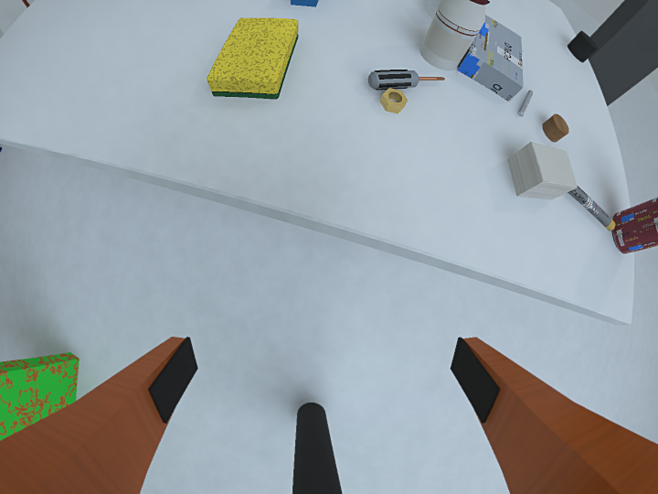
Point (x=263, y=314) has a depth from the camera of 825 millimetres.
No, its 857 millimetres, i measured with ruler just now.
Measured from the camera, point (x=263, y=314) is 857 millimetres away.
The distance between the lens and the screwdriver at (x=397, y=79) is 216 millimetres.
